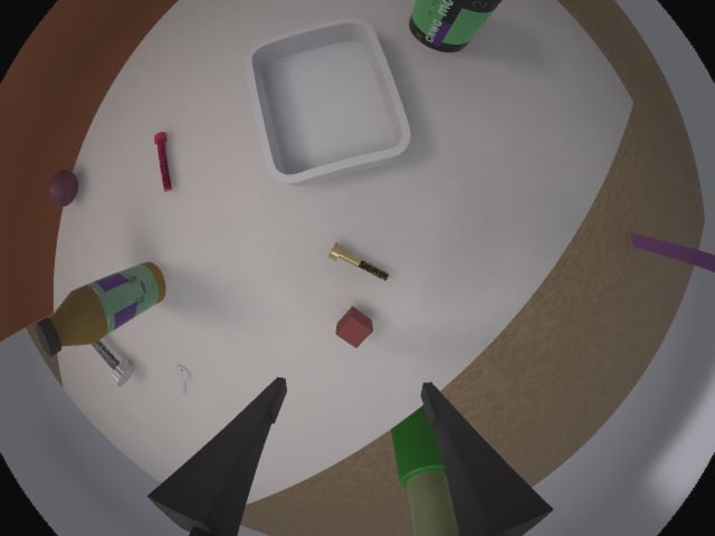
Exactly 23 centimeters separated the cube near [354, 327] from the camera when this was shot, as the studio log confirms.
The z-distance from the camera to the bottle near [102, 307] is 14.1 centimeters.
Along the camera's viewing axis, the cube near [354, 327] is 23 centimeters out.
